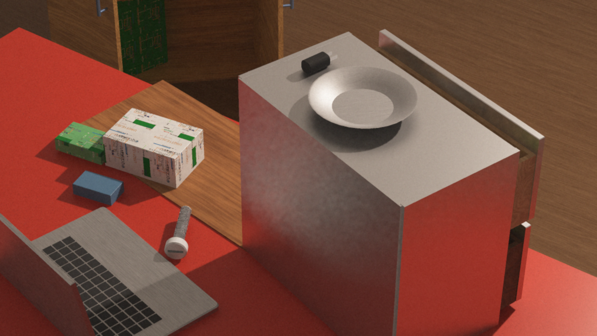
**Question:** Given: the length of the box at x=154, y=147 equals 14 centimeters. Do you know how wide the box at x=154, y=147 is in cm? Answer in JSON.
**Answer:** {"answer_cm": 9}

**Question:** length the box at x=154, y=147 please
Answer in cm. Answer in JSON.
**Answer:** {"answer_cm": 14}

